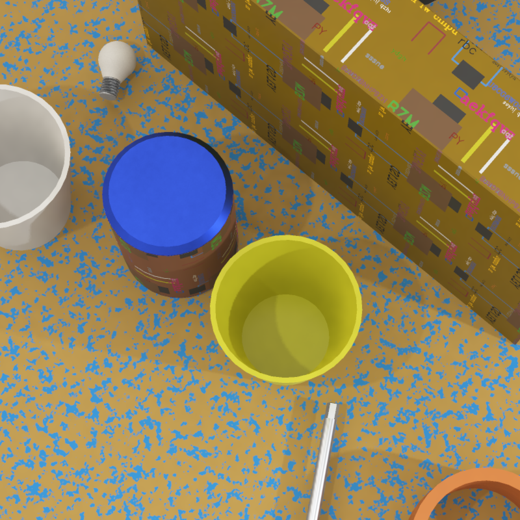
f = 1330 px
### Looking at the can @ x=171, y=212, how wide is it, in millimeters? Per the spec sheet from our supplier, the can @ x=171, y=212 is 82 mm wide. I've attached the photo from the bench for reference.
82 mm.

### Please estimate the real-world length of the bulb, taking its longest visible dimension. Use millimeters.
Roughly 41 mm.

